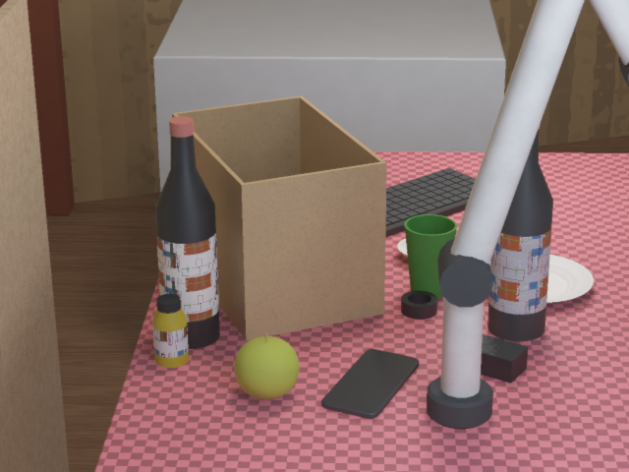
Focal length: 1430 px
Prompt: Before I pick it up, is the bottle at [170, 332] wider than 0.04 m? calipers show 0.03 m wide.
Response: no

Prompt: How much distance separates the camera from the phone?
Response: approx. 1.26 m

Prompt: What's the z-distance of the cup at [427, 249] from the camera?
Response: approx. 1.4 m

